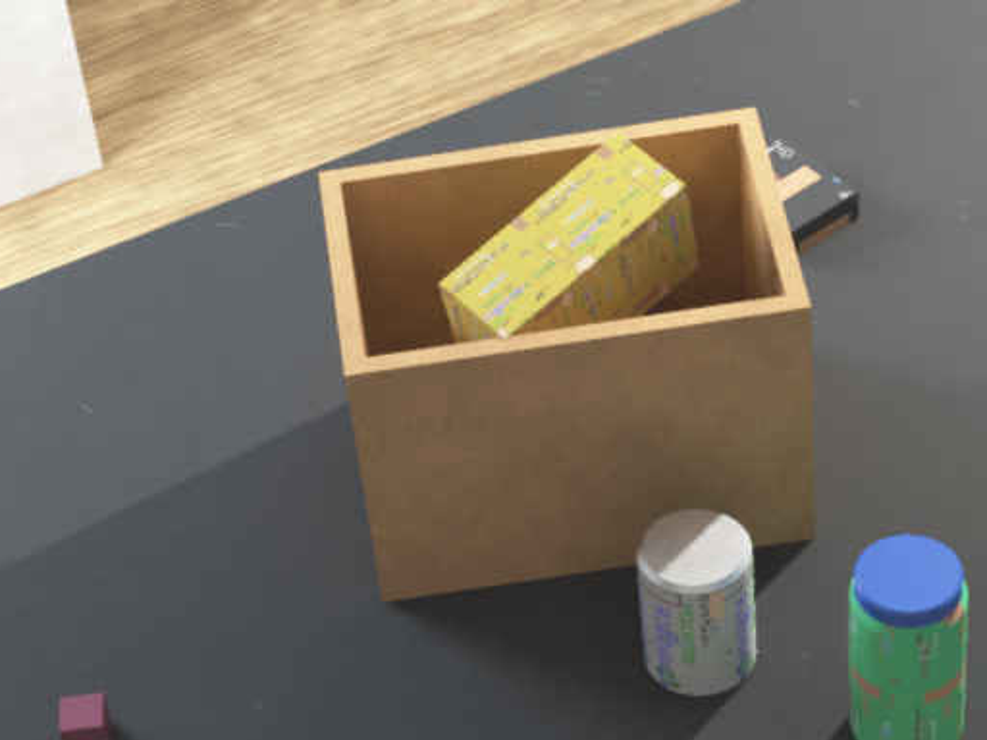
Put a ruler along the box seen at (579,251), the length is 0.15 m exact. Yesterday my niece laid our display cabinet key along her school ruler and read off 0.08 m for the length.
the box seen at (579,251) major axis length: 0.15 m
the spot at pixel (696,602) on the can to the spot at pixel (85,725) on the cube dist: 0.38 m
